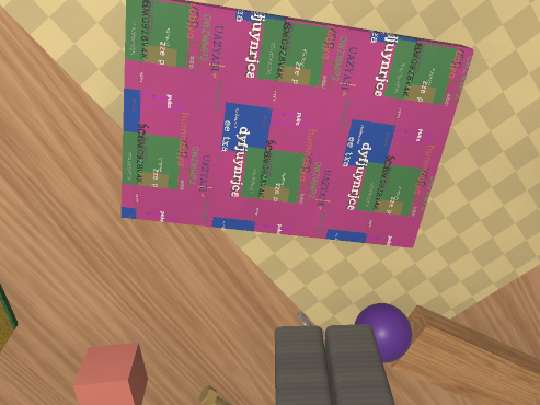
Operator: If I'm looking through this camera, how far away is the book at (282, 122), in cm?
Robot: 27.1
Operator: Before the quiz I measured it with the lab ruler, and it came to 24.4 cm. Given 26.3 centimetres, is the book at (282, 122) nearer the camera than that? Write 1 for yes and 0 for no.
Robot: 1
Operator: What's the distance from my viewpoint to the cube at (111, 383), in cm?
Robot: 29.4
